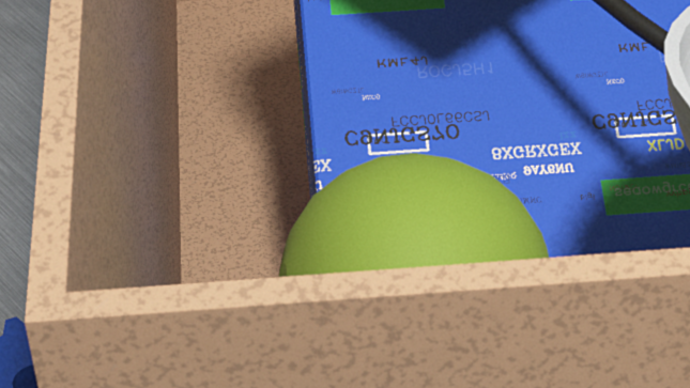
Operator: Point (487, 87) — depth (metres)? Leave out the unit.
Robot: 0.469
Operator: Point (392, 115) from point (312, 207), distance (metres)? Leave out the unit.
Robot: 0.14
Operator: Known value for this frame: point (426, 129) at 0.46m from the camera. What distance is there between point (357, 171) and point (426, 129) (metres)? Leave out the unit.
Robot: 0.137
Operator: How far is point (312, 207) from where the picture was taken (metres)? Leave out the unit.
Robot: 0.326
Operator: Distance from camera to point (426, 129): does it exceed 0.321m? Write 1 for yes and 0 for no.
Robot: 1
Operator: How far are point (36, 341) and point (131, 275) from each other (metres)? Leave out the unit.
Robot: 0.114
